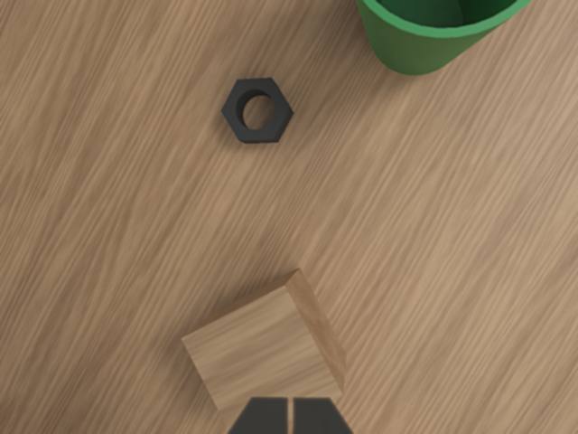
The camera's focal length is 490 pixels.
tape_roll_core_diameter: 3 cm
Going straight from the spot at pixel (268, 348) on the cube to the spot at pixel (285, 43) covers 16 cm.
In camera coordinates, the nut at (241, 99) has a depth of 26 cm.
